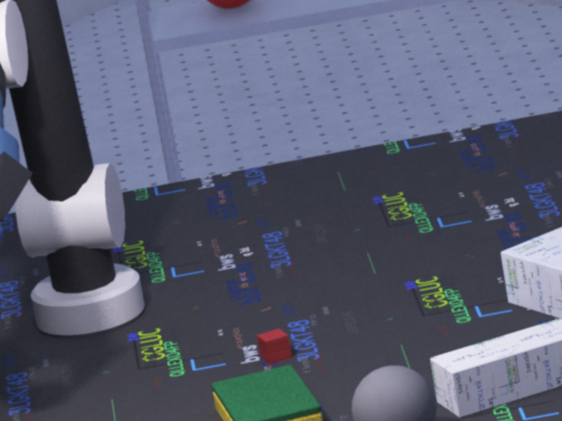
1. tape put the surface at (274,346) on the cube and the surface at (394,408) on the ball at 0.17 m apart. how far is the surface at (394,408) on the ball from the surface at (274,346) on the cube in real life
The stated value is 0.17 m.
